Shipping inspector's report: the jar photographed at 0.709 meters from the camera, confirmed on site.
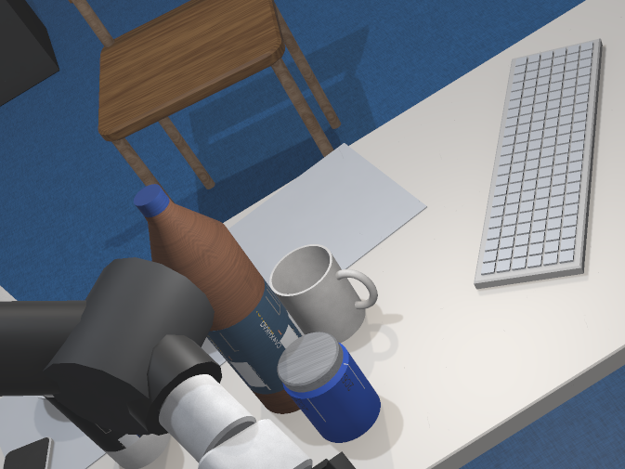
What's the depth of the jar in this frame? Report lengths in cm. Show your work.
Distance from the camera = 70.9 cm (as stated)
No estimate is needed, so the answer is 70.9 cm.
